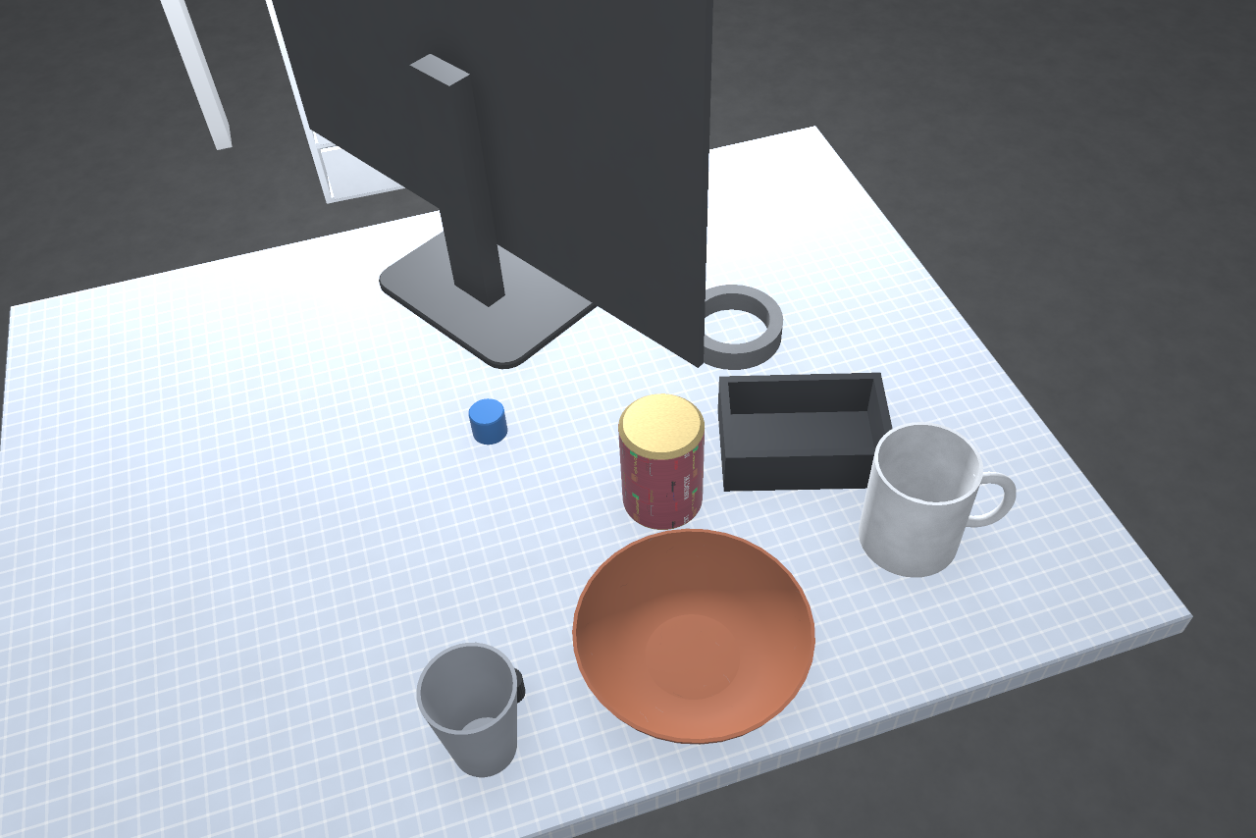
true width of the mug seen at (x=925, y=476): 13.1 centimetres
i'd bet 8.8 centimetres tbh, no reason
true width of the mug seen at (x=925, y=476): 13.1 centimetres
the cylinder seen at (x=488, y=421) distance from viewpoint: 104.5 centimetres
